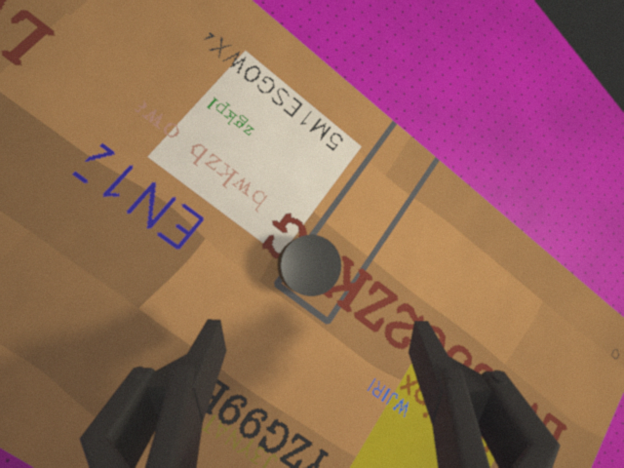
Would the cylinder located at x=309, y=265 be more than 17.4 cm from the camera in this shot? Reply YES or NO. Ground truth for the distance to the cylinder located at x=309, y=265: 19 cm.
YES
